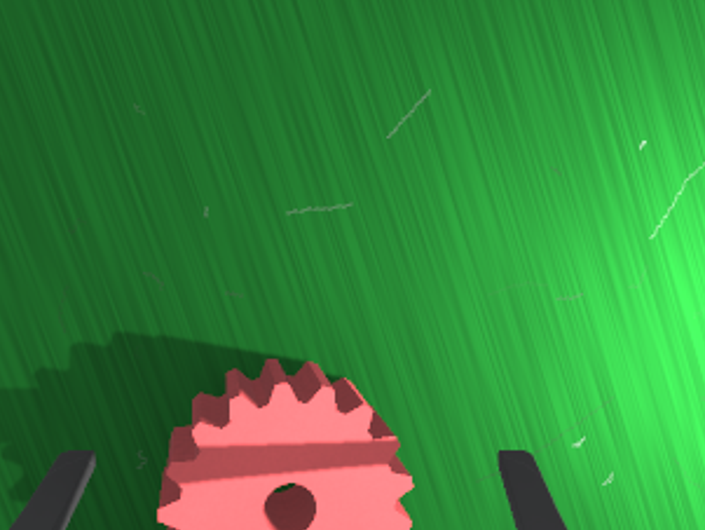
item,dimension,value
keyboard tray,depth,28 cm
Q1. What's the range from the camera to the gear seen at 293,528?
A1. about 15.4 cm

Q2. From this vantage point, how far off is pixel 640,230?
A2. about 18.4 cm

